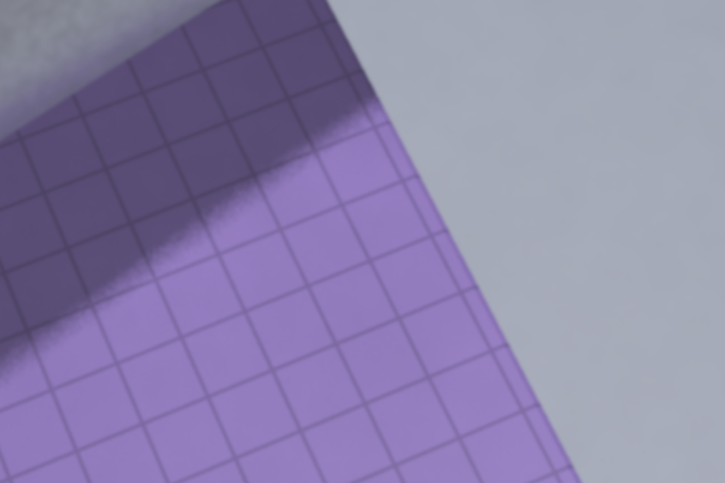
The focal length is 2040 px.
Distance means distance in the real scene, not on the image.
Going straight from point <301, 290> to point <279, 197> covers 0.031 m.
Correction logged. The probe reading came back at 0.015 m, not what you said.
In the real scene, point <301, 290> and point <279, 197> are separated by 0.015 m, point to point.
